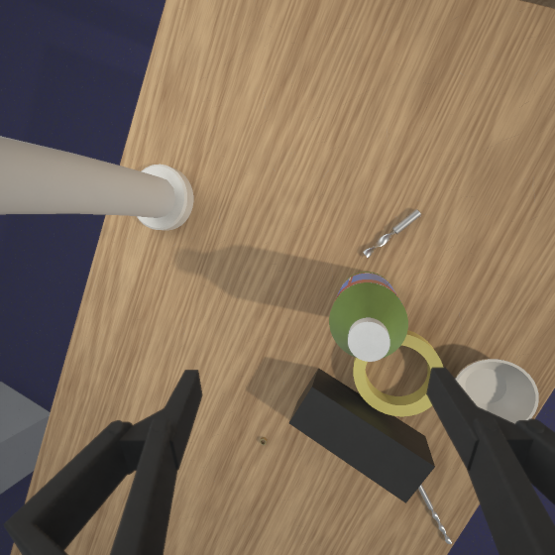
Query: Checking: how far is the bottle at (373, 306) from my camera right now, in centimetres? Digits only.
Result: 26.8
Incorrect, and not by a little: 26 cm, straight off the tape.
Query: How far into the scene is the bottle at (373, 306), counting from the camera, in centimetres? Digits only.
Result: 26
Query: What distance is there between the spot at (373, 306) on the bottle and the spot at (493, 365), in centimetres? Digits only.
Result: 21.5
